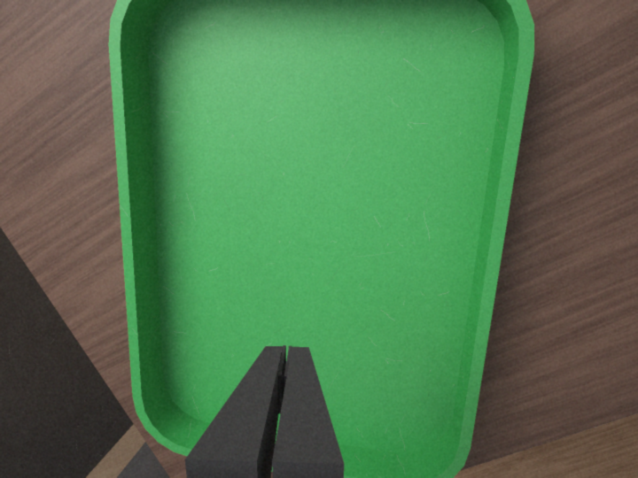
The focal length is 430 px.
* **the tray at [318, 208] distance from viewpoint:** 23 cm
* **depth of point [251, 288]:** 24 cm
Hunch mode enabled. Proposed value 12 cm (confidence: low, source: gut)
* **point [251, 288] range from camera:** 24 cm
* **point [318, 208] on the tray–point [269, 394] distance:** 13 cm
